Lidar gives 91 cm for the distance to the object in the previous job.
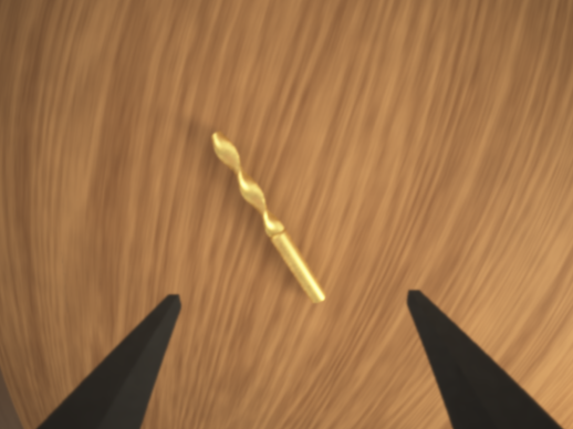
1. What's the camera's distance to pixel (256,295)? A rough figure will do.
20 cm
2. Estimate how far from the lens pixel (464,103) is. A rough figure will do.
16 cm
